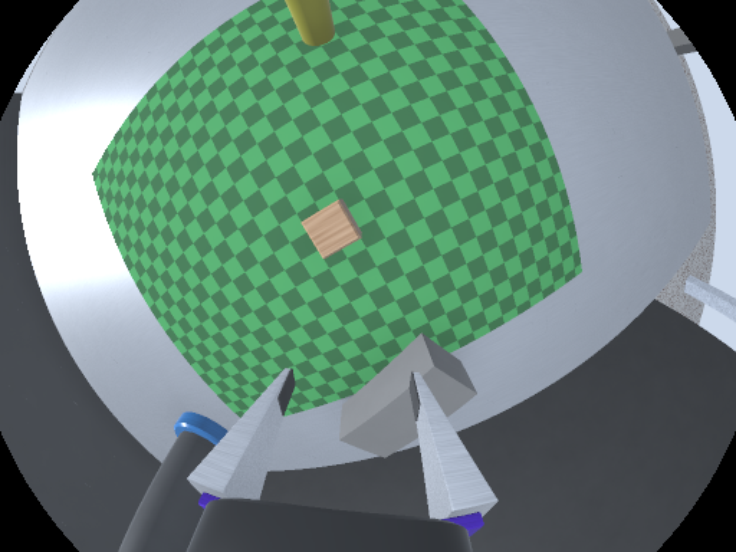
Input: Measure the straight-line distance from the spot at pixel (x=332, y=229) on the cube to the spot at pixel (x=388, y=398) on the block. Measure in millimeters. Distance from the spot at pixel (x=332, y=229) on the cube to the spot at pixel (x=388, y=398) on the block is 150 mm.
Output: 150 mm
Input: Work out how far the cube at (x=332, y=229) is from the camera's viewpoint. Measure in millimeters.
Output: 168 mm
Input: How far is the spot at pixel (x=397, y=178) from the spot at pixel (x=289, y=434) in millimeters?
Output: 344 mm
